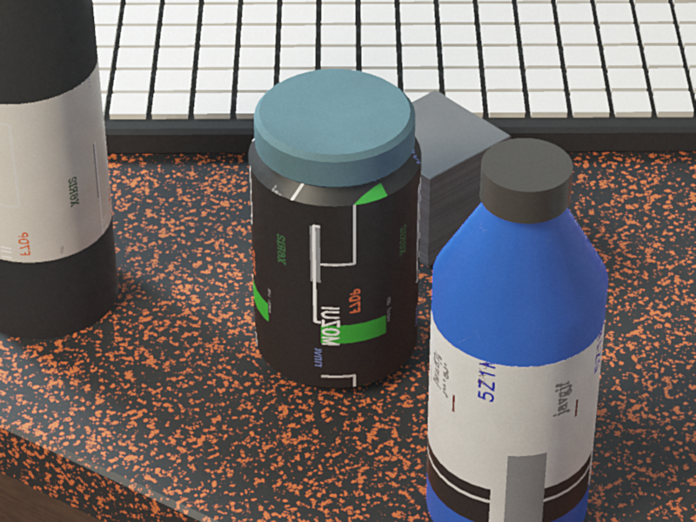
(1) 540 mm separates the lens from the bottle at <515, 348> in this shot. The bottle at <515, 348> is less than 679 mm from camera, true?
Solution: Yes
